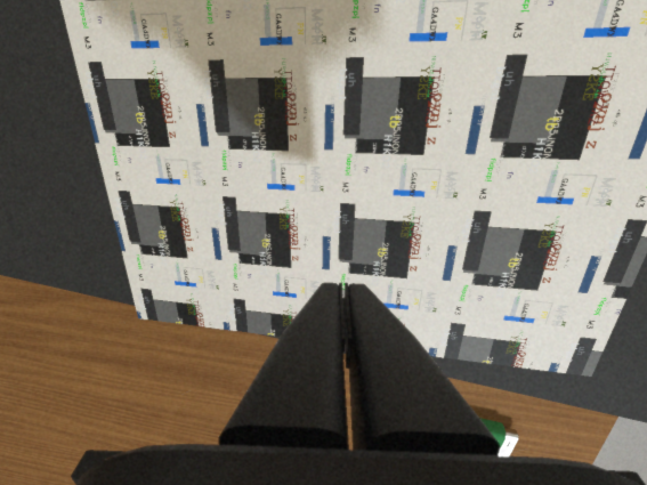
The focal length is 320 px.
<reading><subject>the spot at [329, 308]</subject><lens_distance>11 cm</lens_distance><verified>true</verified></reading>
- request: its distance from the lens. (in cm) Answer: 11 cm
